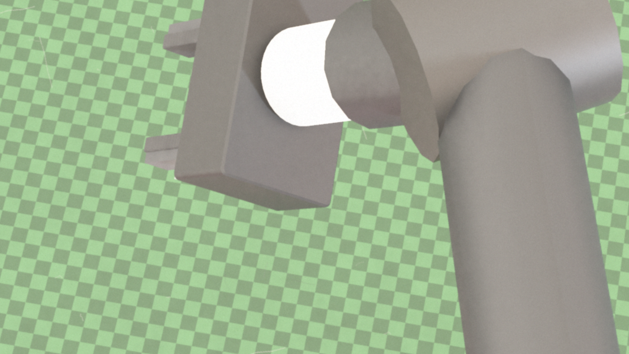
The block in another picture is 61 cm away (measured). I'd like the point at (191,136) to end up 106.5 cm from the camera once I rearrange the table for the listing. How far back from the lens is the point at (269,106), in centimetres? 85.8 cm.
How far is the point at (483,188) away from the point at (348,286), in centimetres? 134.6 cm.
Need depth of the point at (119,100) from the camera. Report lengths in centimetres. 214.5 cm.
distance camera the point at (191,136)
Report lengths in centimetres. 86.4 cm.
